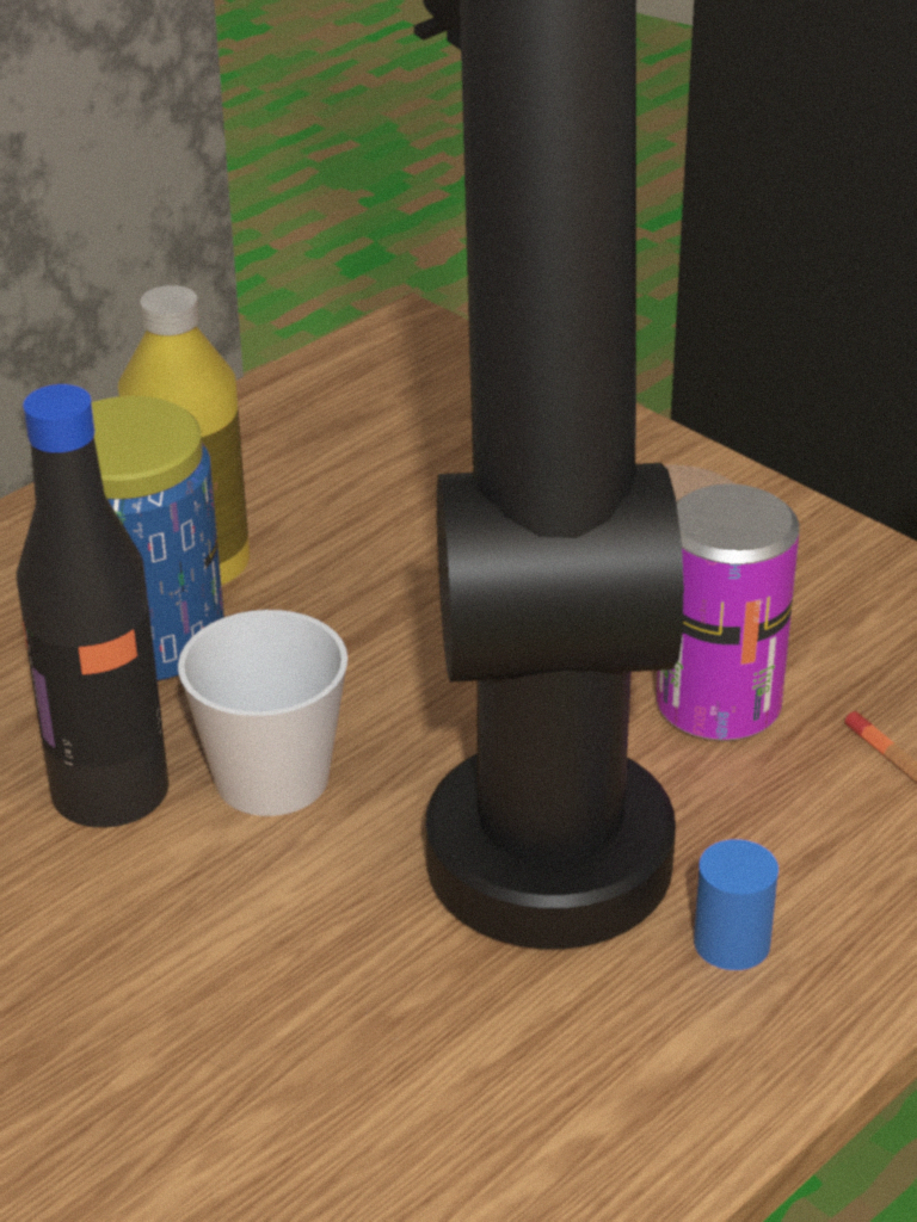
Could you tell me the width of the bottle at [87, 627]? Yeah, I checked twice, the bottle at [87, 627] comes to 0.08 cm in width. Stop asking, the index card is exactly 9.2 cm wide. That 0.08 cm doesn't fit this picture. I'd estimate 5.9 cm.
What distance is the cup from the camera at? 117.1 cm
